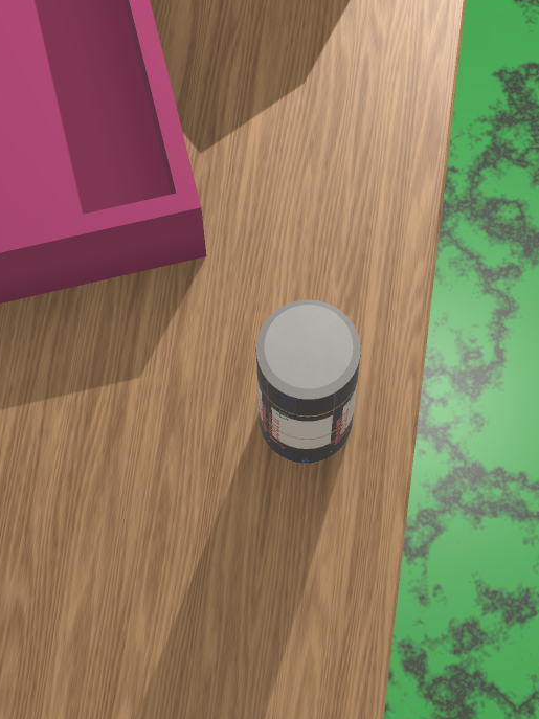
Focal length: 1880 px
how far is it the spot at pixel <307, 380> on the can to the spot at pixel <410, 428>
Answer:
A straight line from the spot at pixel <307, 380> on the can to the spot at pixel <410, 428> would be 0.148 m long.
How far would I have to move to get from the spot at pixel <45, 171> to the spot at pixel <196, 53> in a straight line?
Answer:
In the real scene, the spot at pixel <45, 171> and the spot at pixel <196, 53> are separated by 0.119 m, point to point.
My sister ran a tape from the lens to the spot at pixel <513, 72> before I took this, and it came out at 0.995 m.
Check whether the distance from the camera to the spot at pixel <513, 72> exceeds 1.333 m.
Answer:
no
